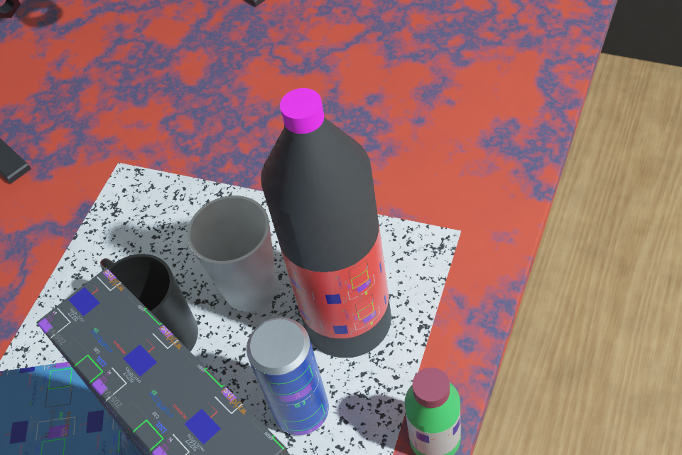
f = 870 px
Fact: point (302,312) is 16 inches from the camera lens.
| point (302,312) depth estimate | 16 inches |
